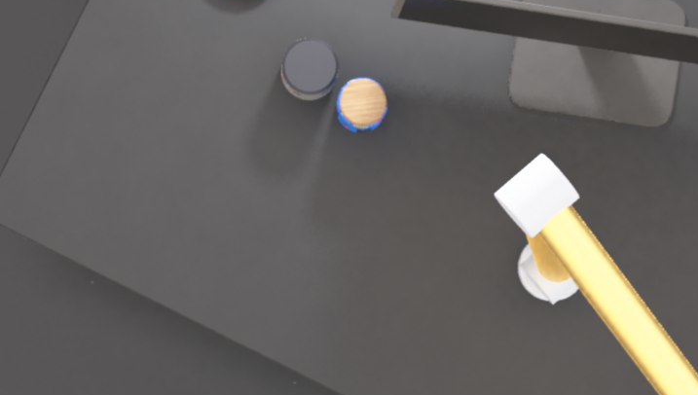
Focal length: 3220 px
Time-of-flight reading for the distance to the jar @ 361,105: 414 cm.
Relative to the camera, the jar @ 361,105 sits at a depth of 414 cm.
